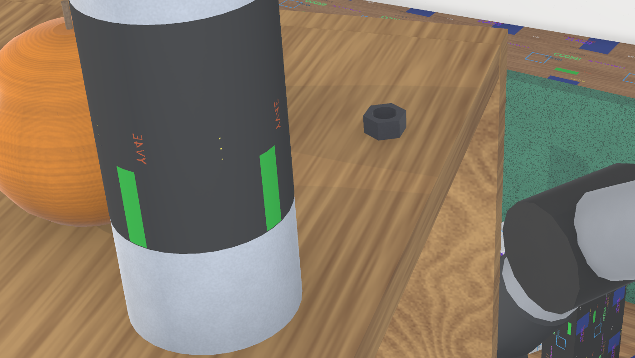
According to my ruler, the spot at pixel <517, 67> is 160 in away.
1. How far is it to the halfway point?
80 in.
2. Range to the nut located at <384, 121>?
~20.4 in.
